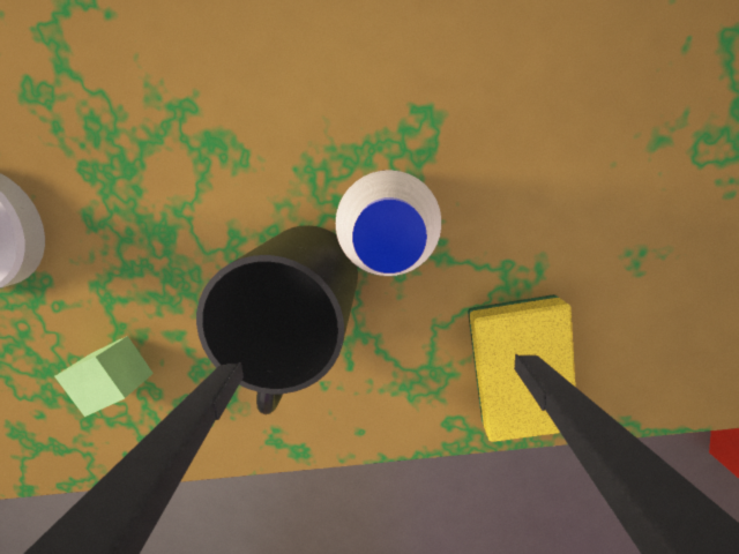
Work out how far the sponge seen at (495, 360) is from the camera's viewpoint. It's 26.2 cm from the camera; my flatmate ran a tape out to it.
26.2 cm
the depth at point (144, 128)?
25.3 cm
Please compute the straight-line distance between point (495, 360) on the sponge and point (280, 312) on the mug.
15 cm
